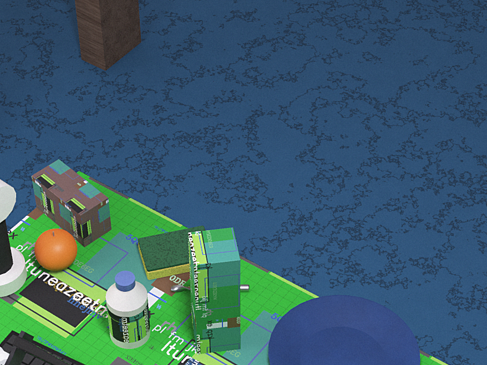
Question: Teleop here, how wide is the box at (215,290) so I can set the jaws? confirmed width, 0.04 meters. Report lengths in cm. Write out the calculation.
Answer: True size ≈ 4.0 cm (your figure)
So the width is 4.0 cm.
